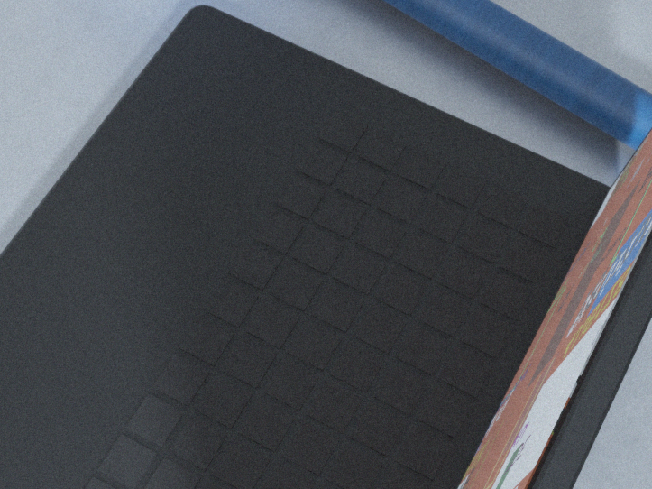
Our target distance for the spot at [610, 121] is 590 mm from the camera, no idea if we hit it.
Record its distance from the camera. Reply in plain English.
Seen from the camera, the spot at [610, 121] lies at a depth of 557 mm.
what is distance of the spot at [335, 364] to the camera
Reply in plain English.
Measured from the camera, the spot at [335, 364] is 503 mm away.
